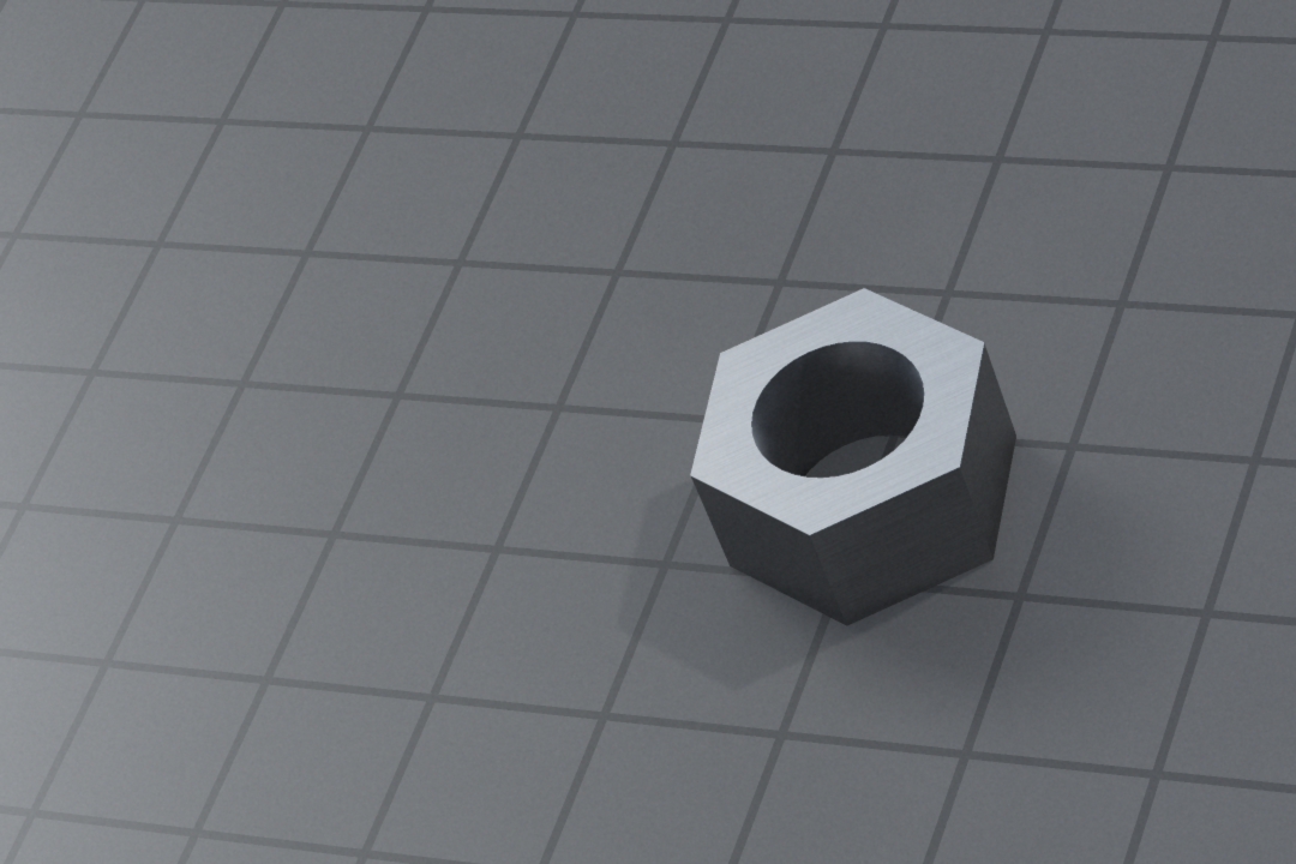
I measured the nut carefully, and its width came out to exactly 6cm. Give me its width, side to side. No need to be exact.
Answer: 6cm
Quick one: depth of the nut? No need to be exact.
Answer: Around 86cm
